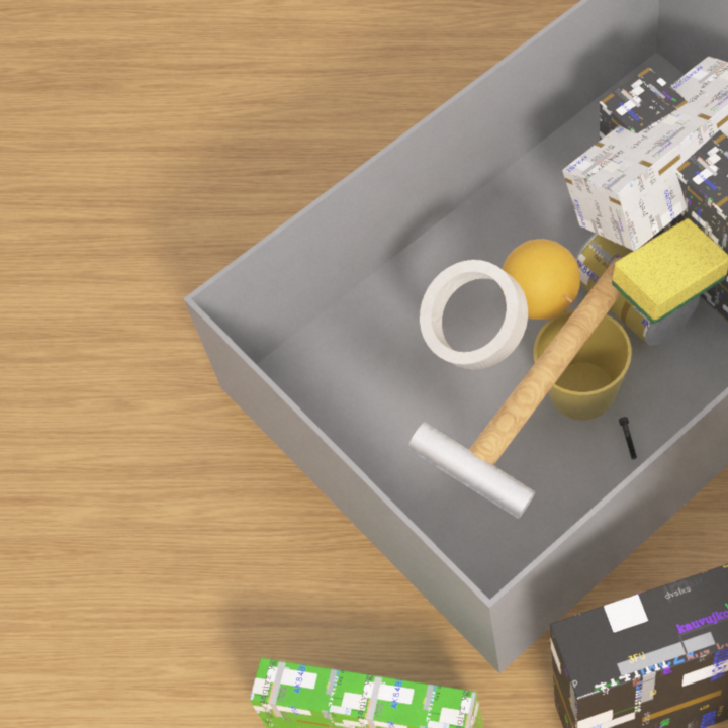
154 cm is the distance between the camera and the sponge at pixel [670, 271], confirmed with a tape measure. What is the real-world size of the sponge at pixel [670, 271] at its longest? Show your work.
Distance = 154.0 cm (from the question)
Endpoints: (626, 299), (714, 241)
Apparent size = √((714 - 626)² + (299 - 241)²) = 105 px
Focal length ≈ 1670 px
Physical size = distance × apparent size / focal length = 154.0 × 105 / 1670 = 9.7 cm
